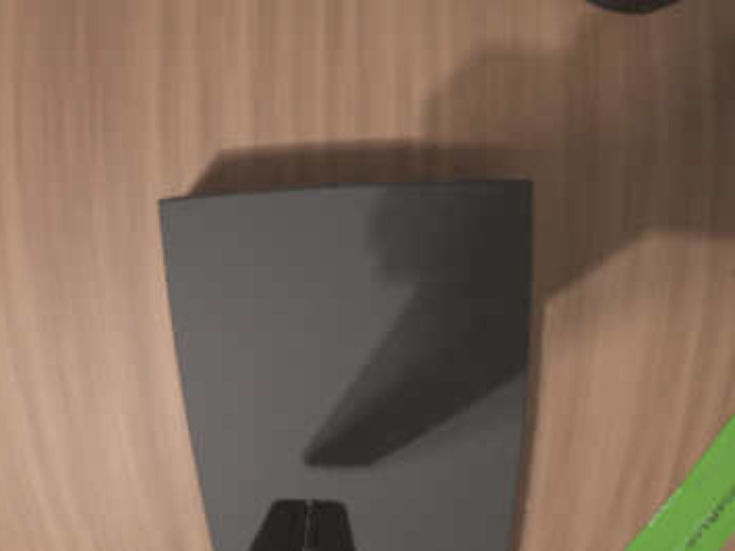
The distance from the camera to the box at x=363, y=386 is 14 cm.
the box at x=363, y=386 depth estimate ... 14 cm
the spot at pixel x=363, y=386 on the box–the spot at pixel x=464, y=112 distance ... 8 cm
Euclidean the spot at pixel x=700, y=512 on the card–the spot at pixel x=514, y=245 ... 16 cm
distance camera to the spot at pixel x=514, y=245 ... 13 cm
